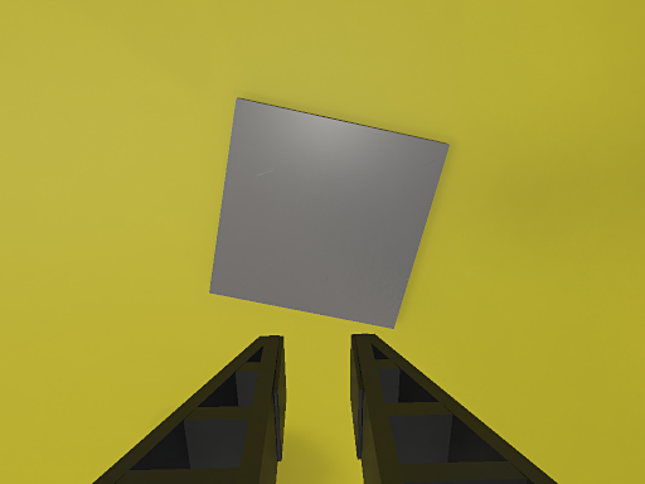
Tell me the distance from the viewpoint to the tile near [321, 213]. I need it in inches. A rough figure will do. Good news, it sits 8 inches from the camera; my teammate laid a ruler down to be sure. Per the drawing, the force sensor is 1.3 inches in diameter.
8 inches.
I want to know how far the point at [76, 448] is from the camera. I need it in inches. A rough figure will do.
~10 inches.
